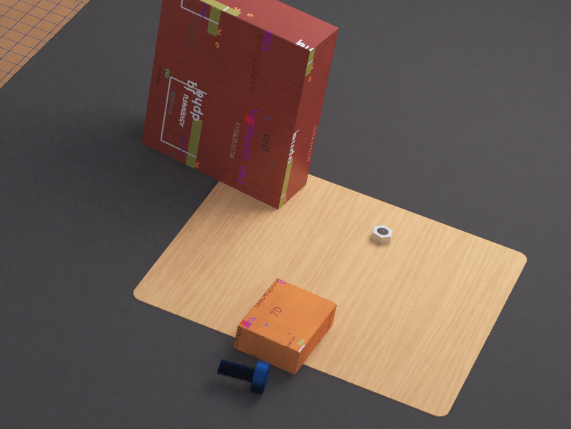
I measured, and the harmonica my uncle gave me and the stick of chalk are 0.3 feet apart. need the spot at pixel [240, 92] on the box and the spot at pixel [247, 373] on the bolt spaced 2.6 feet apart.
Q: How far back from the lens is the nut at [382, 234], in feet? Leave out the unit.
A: 6.9
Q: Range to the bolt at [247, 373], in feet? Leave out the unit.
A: 6.2
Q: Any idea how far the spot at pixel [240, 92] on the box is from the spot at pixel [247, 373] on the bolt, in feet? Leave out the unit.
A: 1.1
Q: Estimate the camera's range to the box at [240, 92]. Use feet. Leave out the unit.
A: 6.8
